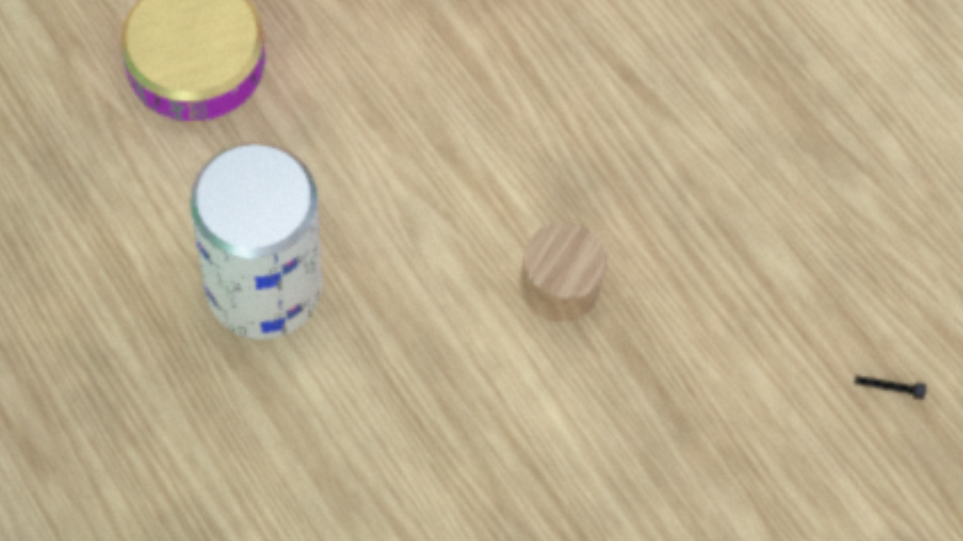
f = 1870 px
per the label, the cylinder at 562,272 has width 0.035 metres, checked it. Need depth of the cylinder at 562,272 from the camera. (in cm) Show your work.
Actual span = 3.5 cm, as given
Edges: (524, 261), (601, 283)
Apparent span = sqrt((601 - 524)**2 + (283 - 261)**2) = 80 px
Depth = focal length * actual span / apparent span = 1870 * 3.5 / 80 = 81.8 cm
